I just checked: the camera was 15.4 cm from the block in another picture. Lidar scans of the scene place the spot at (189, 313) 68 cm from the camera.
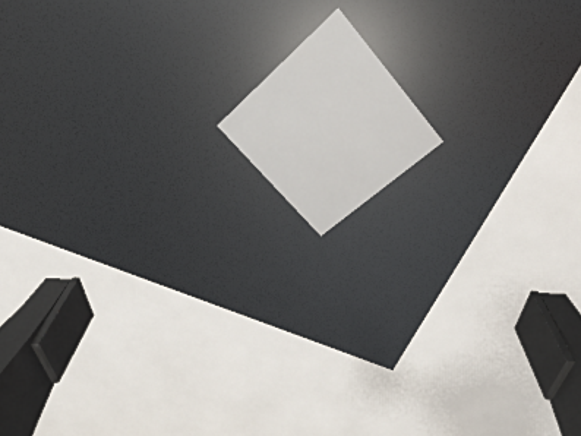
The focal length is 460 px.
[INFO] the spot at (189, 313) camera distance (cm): 68
